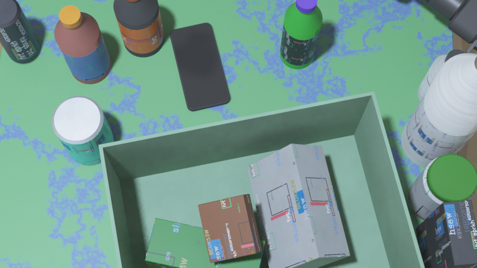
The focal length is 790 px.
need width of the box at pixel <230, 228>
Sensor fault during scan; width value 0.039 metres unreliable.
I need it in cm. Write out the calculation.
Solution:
Distance from the camera: about 105.0 cm
Edges: (203, 233), (255, 222)
Size in pixels = sqrt((255 - 203)^2 + (233 - 222)^2) = 53 px
Physical size = distance from the camera * size in pixels / focal length = 105.0 * 53 / 790 = 7.0 cm
